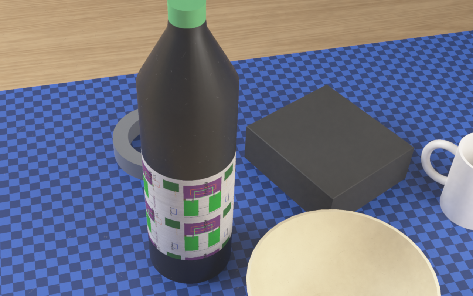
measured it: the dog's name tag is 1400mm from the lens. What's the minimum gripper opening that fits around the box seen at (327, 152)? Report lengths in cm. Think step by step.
Distance from the camera ≈ 83.2 cm
Endpoints: (279, 108), (378, 195)
Apparent size = √((378 − 279)² + (195 − 108)²) = 132 px
Focal length ≈ 700 px
Real size = distance from the camera × apparent size ÷ focal length = 83.2 × 132 ÷ 700 = 15.7 cm
